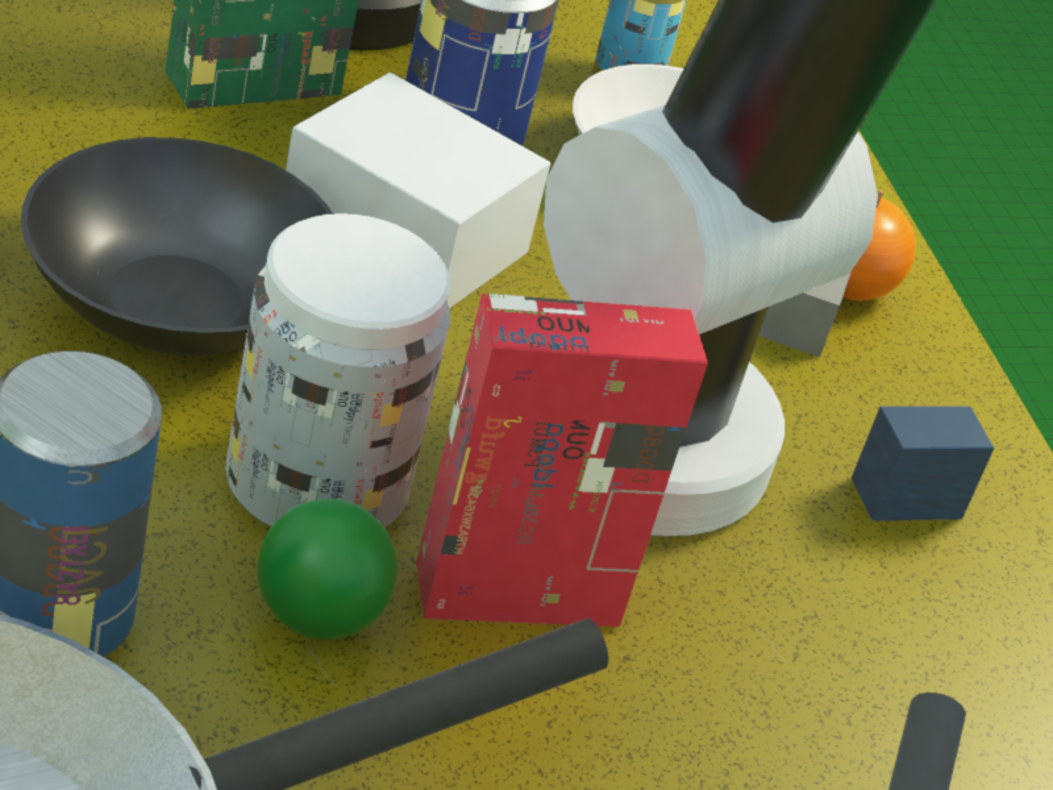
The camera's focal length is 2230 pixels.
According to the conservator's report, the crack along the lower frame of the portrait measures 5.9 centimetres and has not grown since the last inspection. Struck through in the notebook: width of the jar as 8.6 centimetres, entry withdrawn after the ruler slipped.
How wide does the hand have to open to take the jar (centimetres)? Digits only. 8.4
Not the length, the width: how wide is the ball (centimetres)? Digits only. 5.9
